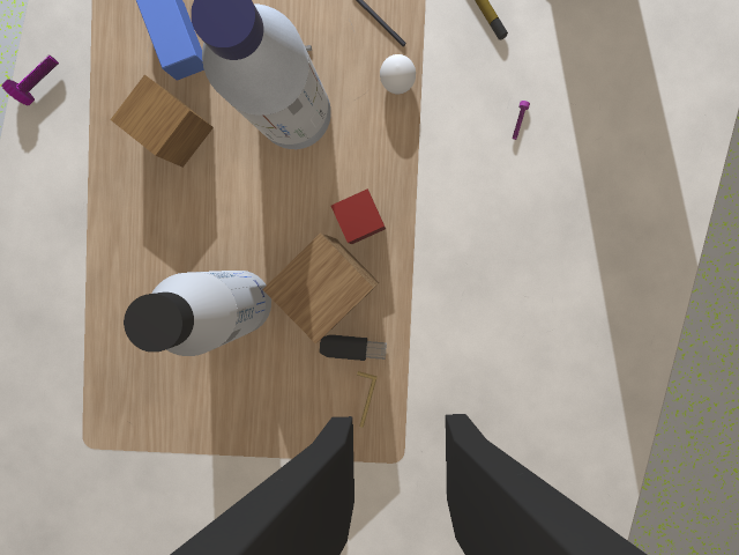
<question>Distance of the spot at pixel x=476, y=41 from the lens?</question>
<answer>13.3 inches.</answer>
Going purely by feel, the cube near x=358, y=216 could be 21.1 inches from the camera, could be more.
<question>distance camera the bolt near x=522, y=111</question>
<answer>13.1 inches.</answer>
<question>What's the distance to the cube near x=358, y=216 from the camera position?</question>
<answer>12.6 inches.</answer>
